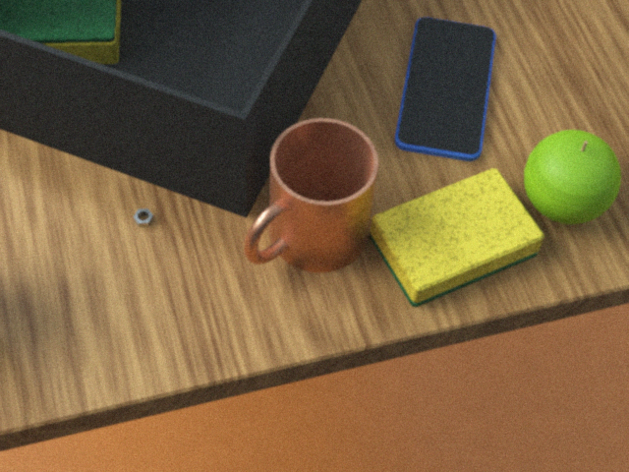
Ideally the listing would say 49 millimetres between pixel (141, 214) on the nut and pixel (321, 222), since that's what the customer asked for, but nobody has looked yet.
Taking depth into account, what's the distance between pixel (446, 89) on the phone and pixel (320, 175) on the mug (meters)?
about 0.148 metres
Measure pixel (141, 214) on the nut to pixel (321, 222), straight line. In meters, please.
about 0.157 metres
